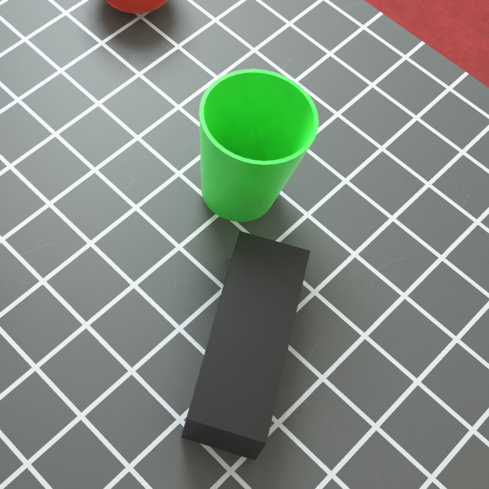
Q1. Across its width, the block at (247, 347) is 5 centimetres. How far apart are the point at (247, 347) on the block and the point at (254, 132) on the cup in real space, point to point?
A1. 17.4 centimetres

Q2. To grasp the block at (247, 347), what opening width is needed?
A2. 5 centimetres

